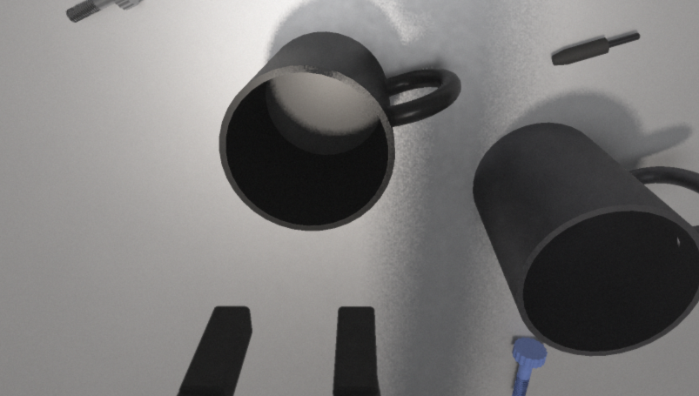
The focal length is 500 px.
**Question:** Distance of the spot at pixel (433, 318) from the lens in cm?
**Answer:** 38 cm

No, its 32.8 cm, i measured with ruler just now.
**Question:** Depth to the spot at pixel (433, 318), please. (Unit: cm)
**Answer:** 32.8 cm

